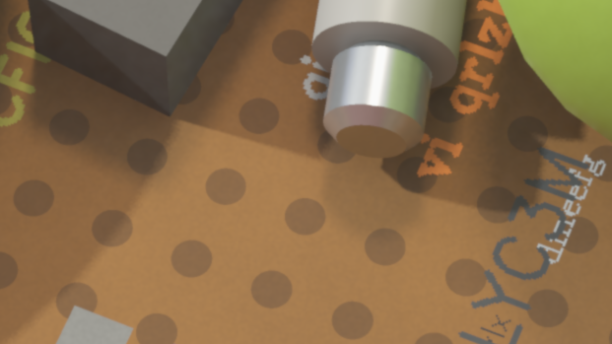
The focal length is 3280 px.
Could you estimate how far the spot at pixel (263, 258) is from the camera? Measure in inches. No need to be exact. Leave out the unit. 19
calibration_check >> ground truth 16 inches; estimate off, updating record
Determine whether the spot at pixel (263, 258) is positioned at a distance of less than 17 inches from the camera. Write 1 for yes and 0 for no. 1
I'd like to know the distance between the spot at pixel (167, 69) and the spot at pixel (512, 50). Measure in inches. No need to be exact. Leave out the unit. 2
